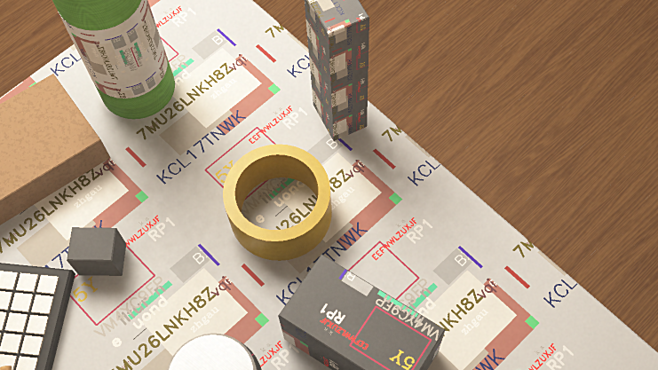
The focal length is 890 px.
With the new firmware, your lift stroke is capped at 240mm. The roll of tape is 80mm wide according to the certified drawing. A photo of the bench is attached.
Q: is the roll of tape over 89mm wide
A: Nope
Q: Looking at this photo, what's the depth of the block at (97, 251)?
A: About 666mm
